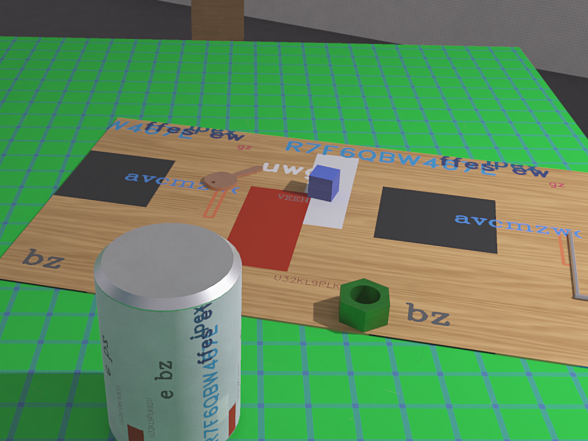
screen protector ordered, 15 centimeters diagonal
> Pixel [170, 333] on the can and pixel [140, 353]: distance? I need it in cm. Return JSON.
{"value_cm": 2.1}
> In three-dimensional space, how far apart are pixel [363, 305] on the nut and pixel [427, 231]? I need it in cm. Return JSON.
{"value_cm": 13.3}
